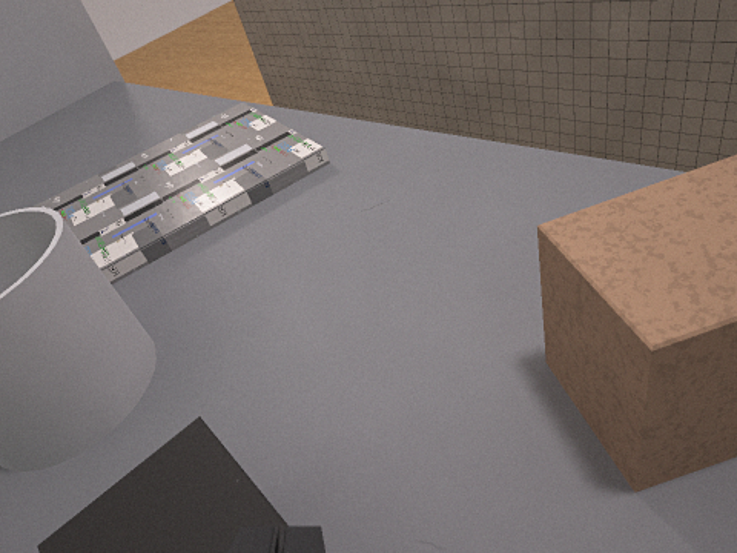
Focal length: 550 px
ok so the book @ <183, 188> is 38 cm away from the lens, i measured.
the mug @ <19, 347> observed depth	20.1 cm
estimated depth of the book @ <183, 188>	38 cm
